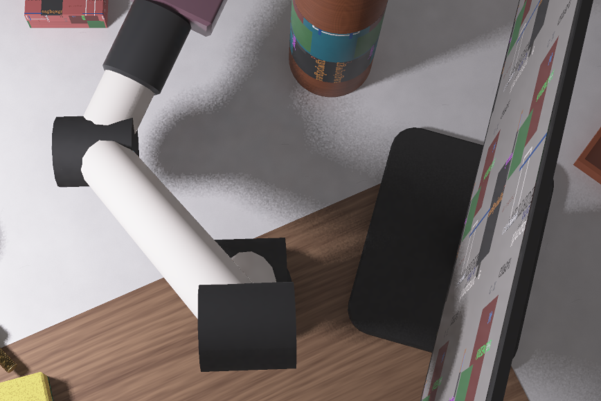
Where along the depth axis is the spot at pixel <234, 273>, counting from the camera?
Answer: around 0.812 m
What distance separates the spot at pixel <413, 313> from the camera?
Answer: around 1.053 m
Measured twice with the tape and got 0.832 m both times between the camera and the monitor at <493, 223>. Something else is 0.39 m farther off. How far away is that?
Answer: 1.222 m
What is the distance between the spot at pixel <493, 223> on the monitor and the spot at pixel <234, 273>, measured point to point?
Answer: around 0.205 m
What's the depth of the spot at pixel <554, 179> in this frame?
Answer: around 1.155 m
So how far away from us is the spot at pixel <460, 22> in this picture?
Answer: around 1.203 m
